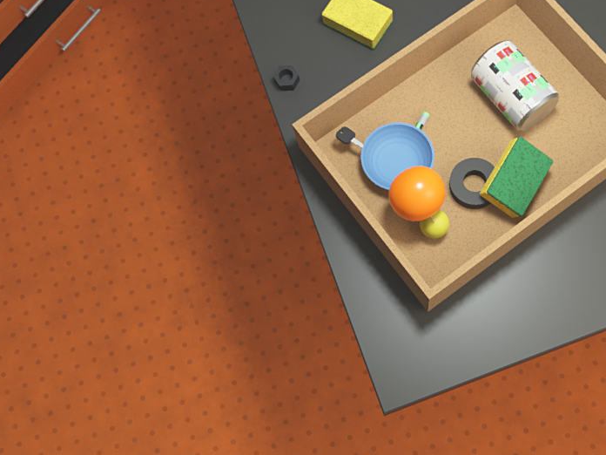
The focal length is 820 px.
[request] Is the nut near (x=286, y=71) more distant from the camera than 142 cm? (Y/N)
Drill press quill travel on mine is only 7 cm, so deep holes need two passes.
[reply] N
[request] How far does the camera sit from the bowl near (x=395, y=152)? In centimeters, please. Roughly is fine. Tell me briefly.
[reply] About 115 cm from the camera.
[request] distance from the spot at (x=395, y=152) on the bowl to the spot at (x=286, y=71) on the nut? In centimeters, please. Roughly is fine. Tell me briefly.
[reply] 20 cm
